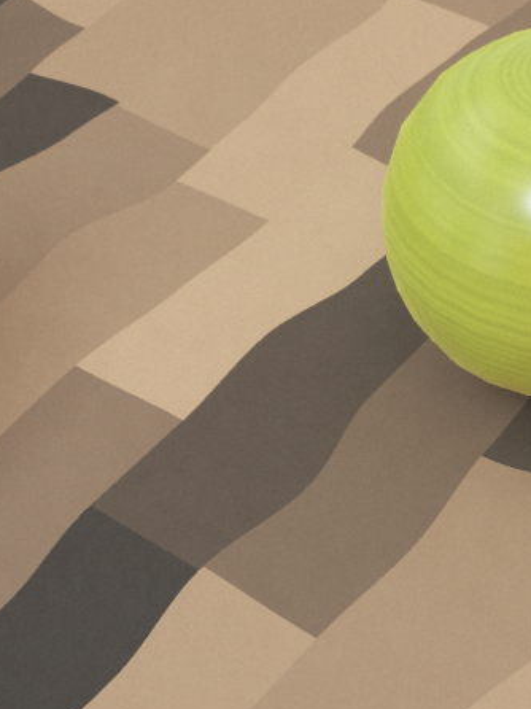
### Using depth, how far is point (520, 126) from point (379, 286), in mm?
Close to 81 mm.

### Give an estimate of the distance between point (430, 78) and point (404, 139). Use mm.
Roughly 112 mm in a straight line.

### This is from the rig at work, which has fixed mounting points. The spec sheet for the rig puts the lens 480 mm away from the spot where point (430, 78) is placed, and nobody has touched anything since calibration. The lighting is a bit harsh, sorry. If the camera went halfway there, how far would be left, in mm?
It works out to 240 mm.

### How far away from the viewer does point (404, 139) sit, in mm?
That's 373 mm.

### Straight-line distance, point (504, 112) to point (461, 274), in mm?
I get 32 mm.

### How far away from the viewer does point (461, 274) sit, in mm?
The camera is 357 mm from point (461, 274).

